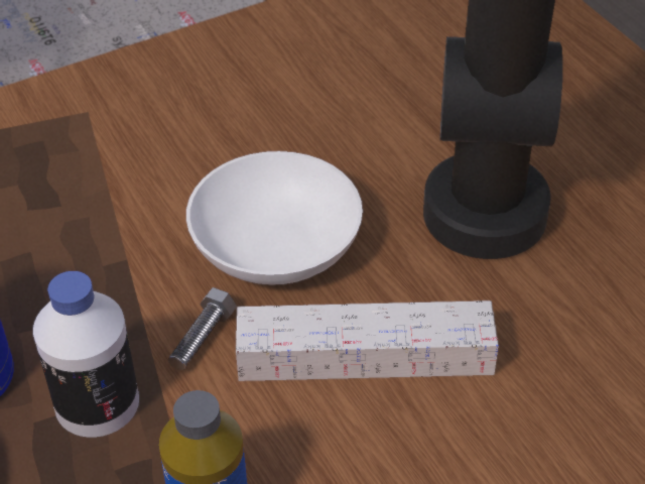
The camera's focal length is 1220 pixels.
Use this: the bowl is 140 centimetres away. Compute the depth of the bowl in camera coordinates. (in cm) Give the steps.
Distance = 140.0 cm (from the question)
There's nothing to calculate: the depth is 140.0 cm.
